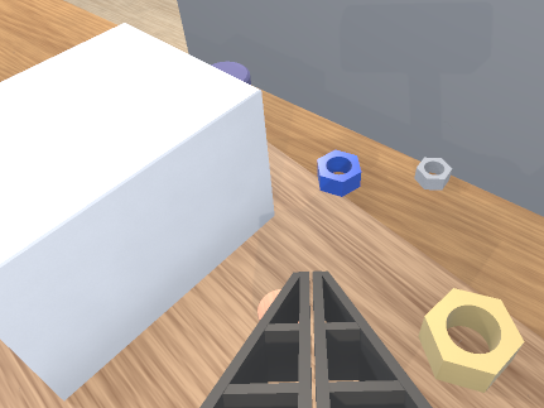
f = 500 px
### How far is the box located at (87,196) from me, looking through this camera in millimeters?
Roughly 194 mm from the viewpoint.

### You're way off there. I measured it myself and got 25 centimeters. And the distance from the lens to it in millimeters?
The answer is 250 mm.

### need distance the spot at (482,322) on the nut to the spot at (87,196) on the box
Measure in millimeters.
I get 239 mm.

